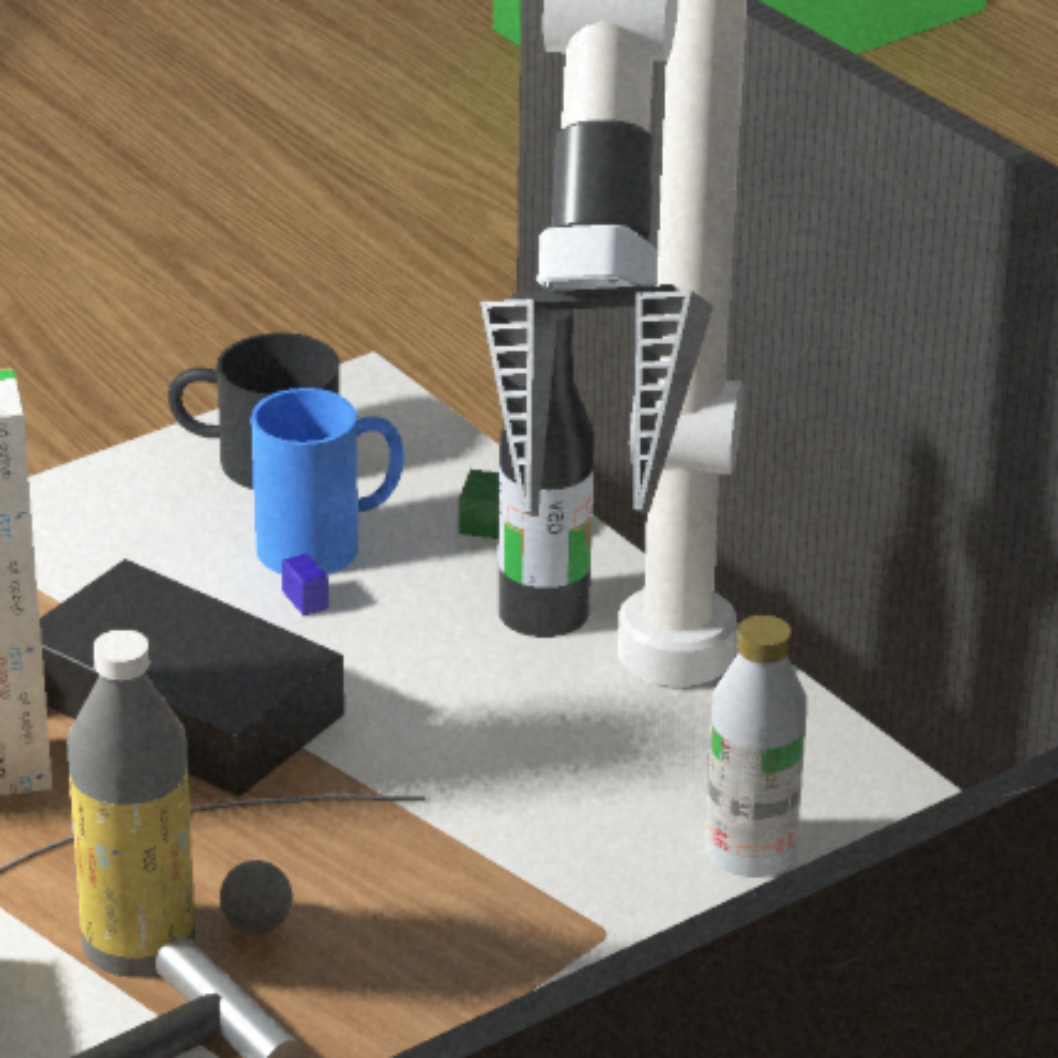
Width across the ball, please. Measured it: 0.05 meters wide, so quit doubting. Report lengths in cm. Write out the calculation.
True size = 5.0 cm (given)
Answer: 5.0 cm
